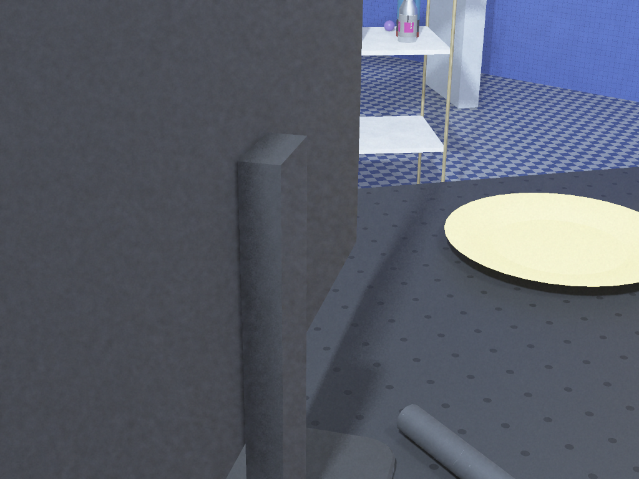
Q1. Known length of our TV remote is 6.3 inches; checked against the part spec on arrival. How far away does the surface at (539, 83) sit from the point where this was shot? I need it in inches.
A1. The camera is 174.6 inches from the surface at (539, 83).

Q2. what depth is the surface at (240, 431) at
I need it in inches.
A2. Its depth is about 23.2 inches.

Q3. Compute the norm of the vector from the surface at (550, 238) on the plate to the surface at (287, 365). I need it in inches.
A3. It's about 24 inches.

